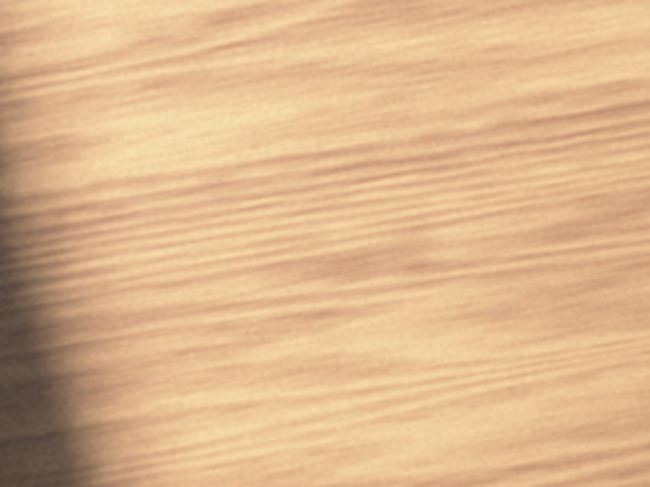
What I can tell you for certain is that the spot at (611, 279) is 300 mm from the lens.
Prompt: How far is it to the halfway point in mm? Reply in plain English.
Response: It works out to 150 mm.

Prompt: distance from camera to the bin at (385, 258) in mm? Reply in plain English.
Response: Seen from the camera, the bin at (385, 258) lies at a depth of 299 mm.

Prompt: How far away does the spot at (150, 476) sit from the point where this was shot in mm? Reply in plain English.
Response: Along the camera's viewing axis, the spot at (150, 476) is 317 mm out.

